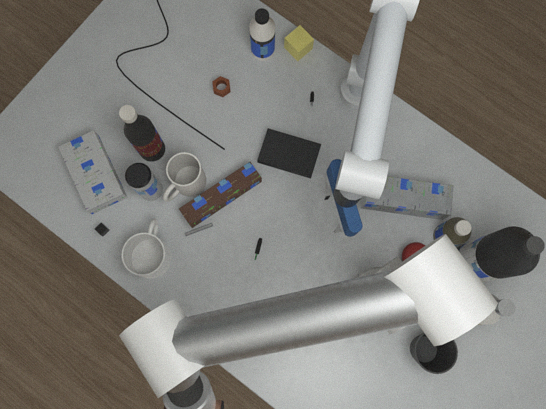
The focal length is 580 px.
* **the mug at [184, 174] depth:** 1.28m
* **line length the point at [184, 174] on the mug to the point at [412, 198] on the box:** 0.5m
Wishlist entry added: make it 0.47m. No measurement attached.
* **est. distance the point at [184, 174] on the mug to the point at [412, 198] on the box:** 0.5m
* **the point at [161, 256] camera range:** 1.24m
